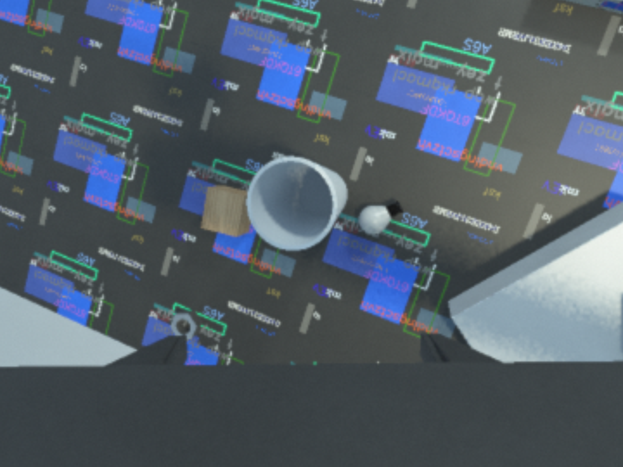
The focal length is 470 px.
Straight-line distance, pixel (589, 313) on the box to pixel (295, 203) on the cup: 0.247 m.
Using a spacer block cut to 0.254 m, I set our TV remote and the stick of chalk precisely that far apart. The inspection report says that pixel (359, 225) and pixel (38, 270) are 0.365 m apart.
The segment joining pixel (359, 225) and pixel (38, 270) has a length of 0.365 m.
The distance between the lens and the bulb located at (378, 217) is 0.405 m.
